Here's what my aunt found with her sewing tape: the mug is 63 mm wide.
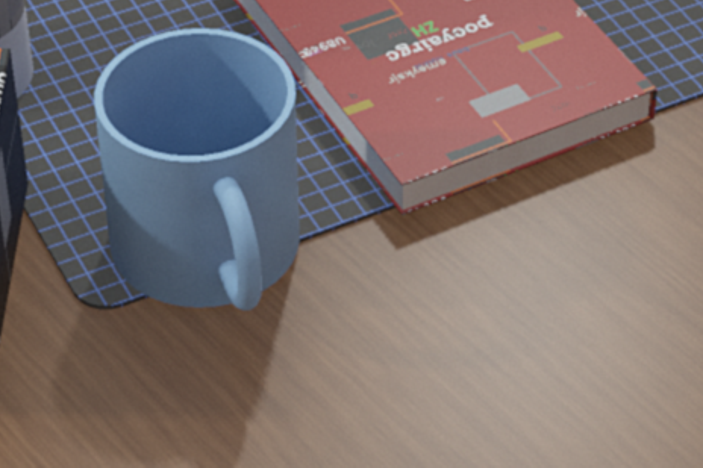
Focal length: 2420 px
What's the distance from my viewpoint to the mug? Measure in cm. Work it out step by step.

True size = 6.3 cm (your figure)
Opposite edges: (102, 173), (296, 167)
Size in pixels = sqrt((296 - 102)^2 + (173 - 167)^2) = 194 px
Distance from the camera = focal length * true size / size in pixels = 2420 * 6.3 / 194 = 78.6 cm
